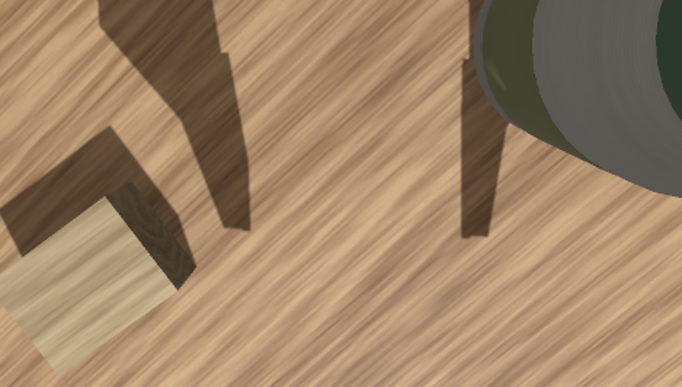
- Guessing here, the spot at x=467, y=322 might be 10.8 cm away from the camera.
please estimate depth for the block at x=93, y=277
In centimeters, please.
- 17.5 cm
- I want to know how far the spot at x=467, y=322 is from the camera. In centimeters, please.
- 19.5 cm
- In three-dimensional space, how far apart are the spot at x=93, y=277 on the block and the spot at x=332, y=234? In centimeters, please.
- 5.5 cm
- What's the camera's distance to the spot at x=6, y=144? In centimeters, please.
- 19.1 cm
